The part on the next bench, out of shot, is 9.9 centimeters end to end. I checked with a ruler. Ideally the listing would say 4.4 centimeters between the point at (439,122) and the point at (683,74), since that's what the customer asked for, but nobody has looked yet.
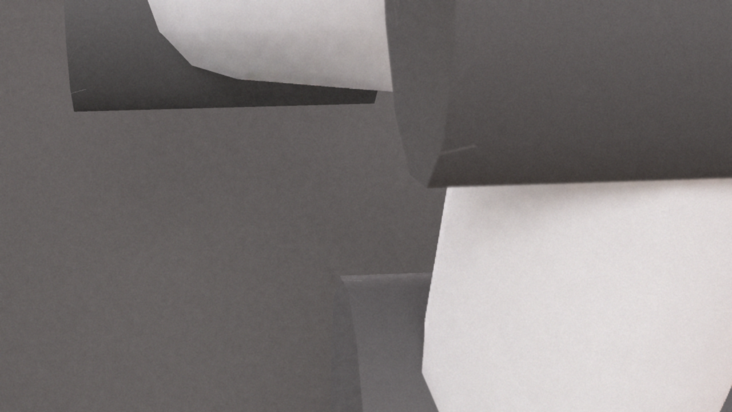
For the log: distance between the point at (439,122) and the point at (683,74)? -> Approximately 3.3 centimeters.
